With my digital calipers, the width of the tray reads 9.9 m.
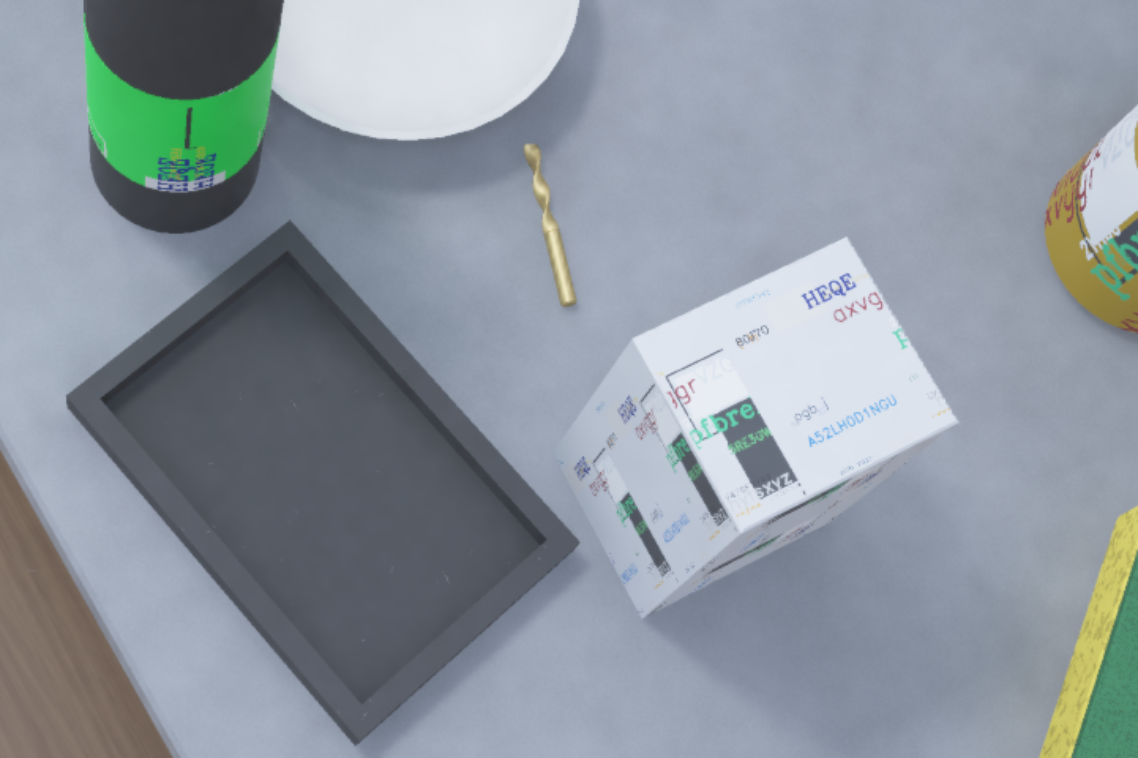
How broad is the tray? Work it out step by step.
9.9 m can't be right, so I'll go by the picture.
Depth ≈ 72.4 cm
Edge pixels: (208, 572), (432, 380)
Apparent span = √((432 - 208)² + (572 - 380)²) = 295 px
Focal length ≈ 2200 px
Physical span = depth × apparent span / focal length = 72.4 × 295 / 2200 = 9.7 cm
